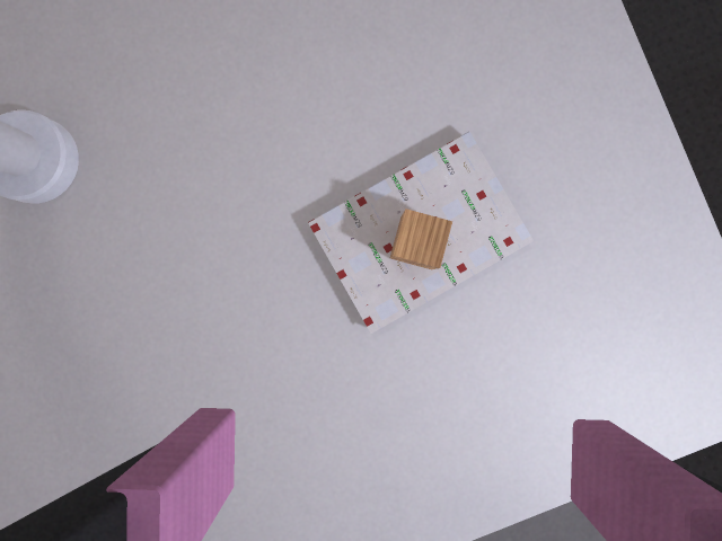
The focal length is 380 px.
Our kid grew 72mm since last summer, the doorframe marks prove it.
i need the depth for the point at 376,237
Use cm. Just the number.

37.1

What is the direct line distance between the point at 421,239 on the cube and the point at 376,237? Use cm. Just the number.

5.7

